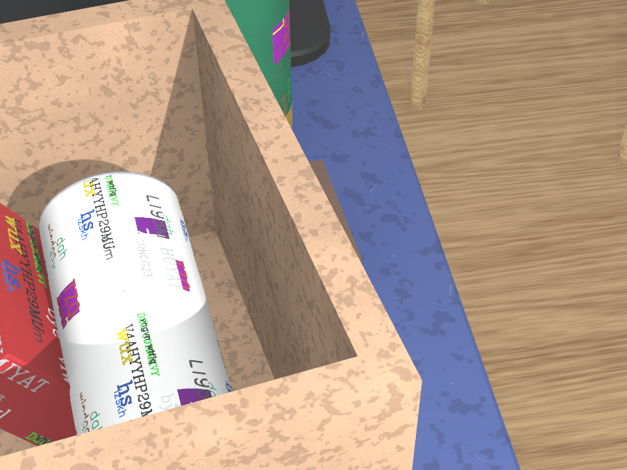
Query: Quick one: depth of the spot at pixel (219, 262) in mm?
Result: 456 mm.
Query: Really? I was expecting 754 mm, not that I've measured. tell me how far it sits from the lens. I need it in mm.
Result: 456 mm.
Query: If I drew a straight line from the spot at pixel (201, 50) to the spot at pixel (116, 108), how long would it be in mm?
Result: 44 mm.
